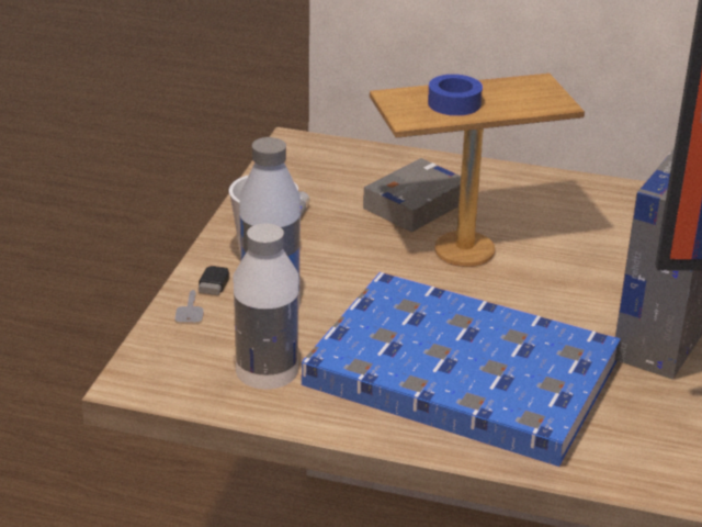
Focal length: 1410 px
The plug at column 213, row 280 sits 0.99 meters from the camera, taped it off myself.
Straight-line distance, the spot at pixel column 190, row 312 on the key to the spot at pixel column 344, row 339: 0.12 meters.
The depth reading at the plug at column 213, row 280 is 0.99 meters.
